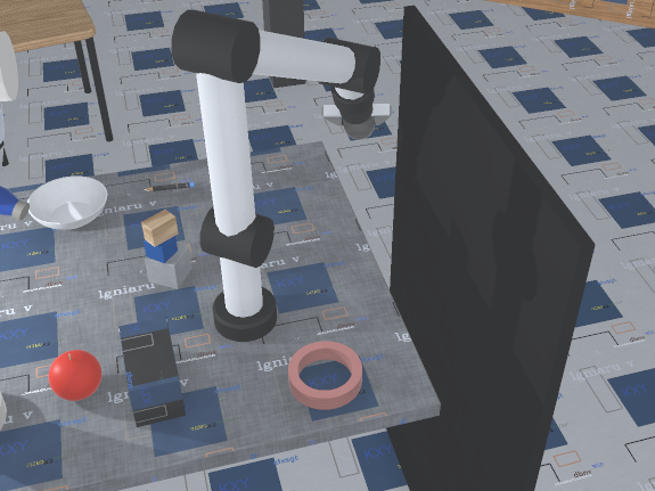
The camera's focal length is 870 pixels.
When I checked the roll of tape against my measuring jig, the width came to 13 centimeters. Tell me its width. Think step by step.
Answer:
True size = 13.0 cm (as stated)
No estimate is needed, so the answer is 13.0 cm.
